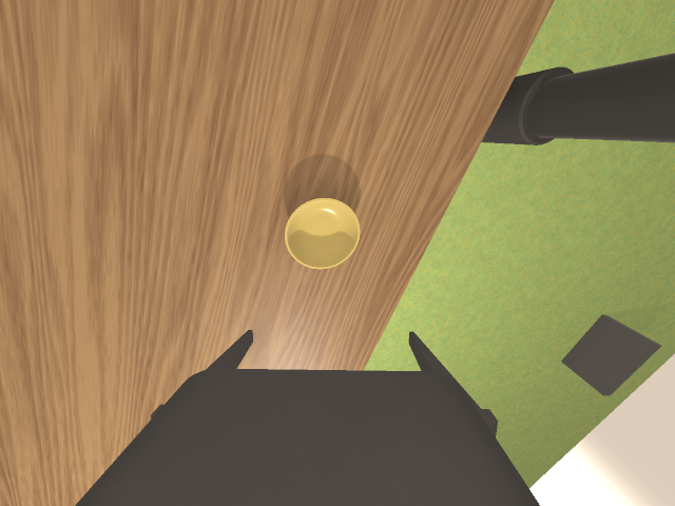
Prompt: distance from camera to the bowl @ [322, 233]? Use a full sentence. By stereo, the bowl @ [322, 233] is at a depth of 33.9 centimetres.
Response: The z-distance from the camera to the bowl @ [322, 233] is 33.9 centimetres.

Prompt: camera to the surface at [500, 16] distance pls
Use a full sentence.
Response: Relative to the camera, the surface at [500, 16] sits at a depth of 27.8 centimetres.

